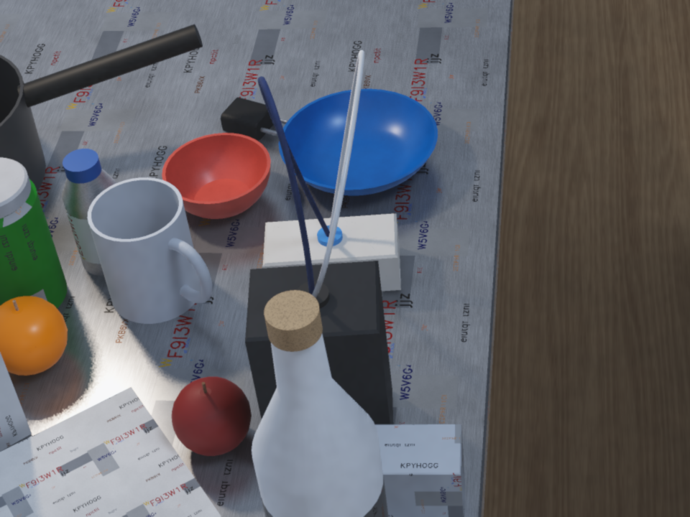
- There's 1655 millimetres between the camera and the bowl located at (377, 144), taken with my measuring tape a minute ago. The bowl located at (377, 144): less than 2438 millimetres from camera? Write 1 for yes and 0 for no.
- 1
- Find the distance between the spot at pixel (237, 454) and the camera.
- 1348 millimetres.
